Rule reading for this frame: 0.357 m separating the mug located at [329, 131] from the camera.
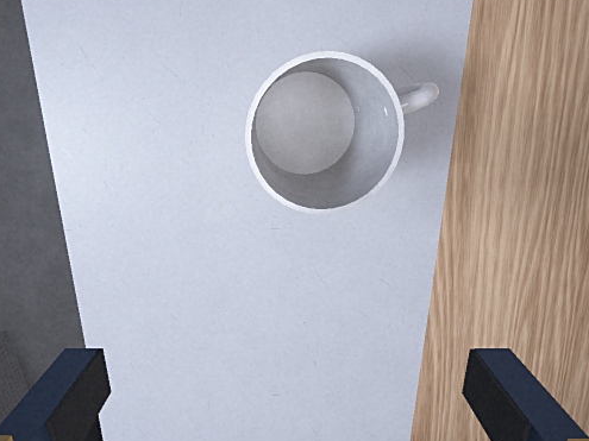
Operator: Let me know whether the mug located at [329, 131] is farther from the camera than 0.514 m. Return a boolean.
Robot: false
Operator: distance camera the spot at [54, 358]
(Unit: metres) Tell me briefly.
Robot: 1.515 m from the camera.
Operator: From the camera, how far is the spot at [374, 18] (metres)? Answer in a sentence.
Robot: It's 0.336 m away.
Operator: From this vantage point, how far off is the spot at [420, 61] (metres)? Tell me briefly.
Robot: Depth: 0.35 m.
